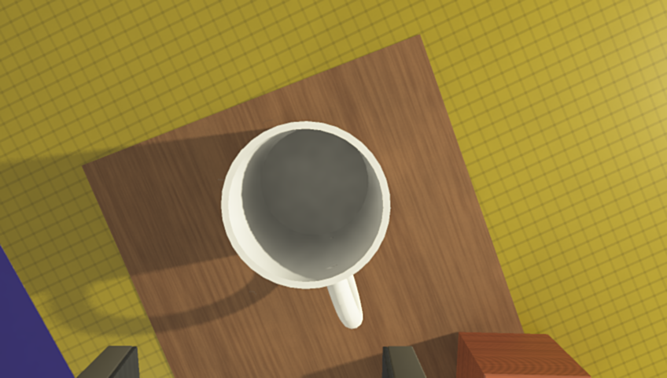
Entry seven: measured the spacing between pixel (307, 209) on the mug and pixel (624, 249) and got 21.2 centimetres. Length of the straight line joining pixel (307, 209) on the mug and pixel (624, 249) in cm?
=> 21.2 centimetres
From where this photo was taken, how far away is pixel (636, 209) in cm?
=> about 33.7 centimetres
